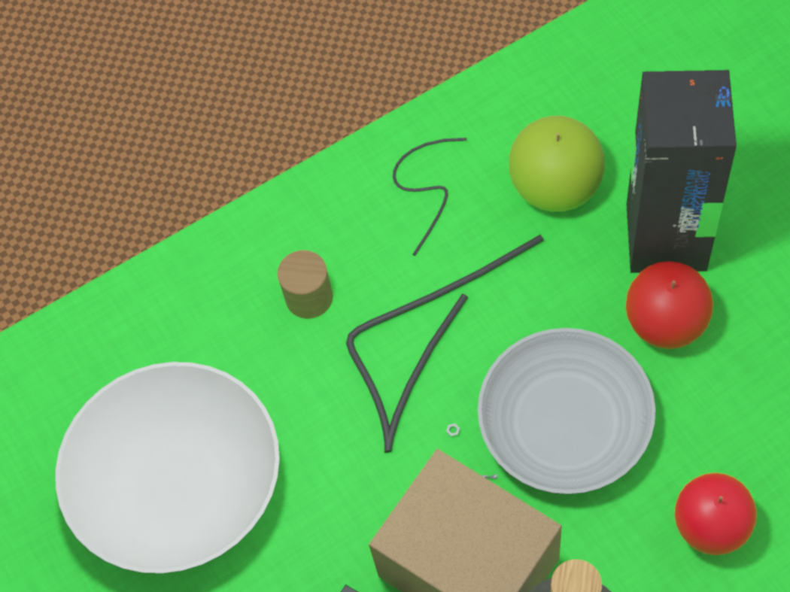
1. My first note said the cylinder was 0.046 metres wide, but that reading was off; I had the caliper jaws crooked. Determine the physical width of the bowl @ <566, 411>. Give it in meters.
Looks like 0.144 metres.
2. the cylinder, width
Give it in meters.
It measures about 0.039 metres.
